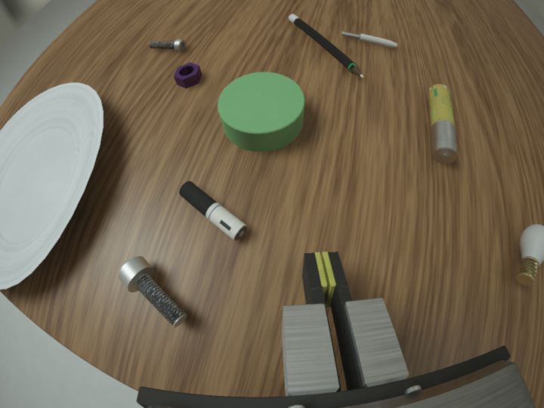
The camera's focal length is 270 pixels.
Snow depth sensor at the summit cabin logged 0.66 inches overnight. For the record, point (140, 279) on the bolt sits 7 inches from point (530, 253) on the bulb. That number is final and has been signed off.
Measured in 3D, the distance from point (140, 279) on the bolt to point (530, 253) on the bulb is 7 inches.
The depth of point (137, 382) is 3 inches.
